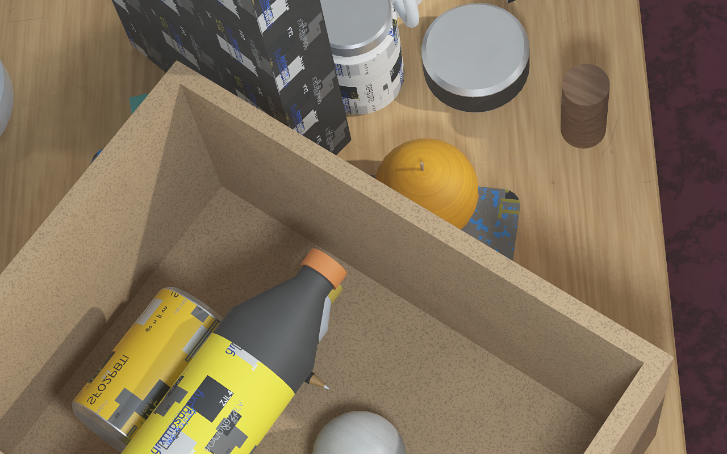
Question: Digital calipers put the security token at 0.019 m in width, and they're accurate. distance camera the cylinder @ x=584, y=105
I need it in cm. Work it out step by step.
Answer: True size ≈ 3.4 cm
Endpoints: (561, 104), (607, 108)
Size in the image = √((607 − 561)² + (108 − 104)²) = 46 px
Focal length ≈ 1630 px
Distance = focal length × true size / size in the image = 1630 × 3.4 / 46 = 120.5 cm
